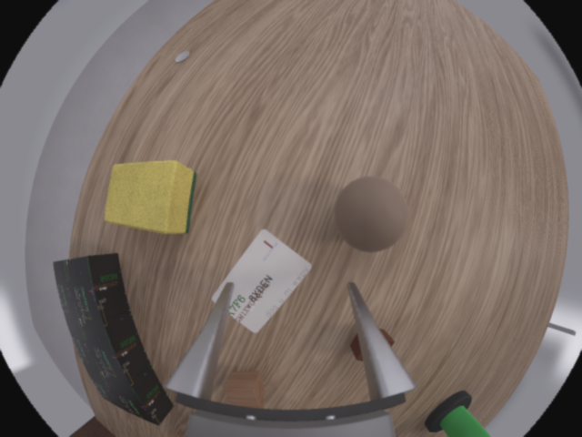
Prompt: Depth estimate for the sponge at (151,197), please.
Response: 14cm, roughly.

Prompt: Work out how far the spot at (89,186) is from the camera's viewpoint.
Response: Roughly 18cm from the viewpoint.

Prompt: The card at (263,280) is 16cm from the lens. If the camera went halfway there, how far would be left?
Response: It works out to 8cm.

